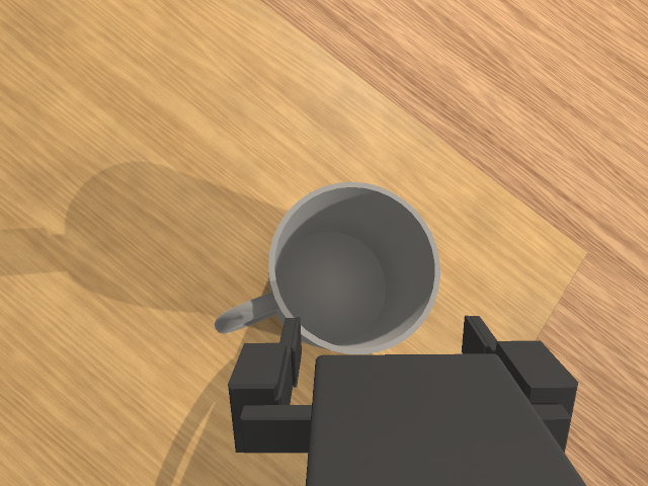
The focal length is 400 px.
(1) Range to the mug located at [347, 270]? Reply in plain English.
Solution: Maybe 306 millimetres.
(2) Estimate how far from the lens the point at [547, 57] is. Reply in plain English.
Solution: Approximately 1186 millimetres.
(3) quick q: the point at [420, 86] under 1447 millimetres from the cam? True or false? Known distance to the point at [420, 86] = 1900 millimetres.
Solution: false
